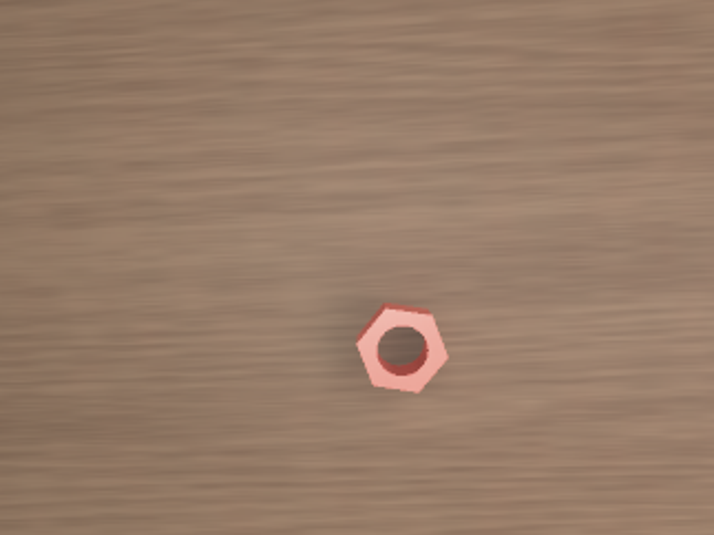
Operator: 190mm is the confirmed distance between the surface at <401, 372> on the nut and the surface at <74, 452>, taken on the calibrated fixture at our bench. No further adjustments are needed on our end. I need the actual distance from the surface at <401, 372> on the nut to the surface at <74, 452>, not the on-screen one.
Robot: It comes to 190mm.
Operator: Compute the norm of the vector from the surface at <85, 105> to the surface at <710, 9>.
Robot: It comes to 303mm.
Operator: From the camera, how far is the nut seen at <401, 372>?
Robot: 299mm.
